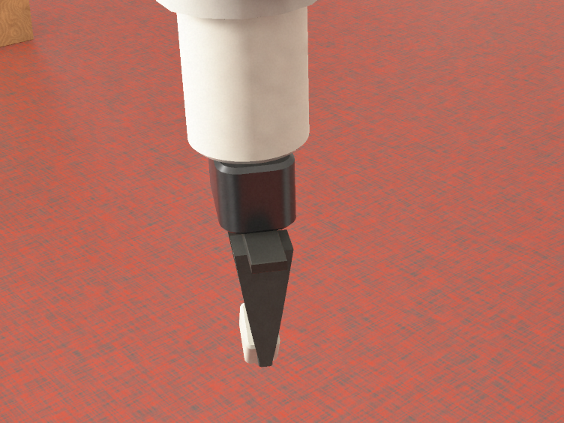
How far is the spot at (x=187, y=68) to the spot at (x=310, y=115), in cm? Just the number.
265.2
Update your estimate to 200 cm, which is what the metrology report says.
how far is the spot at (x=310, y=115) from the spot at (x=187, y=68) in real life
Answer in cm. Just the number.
200
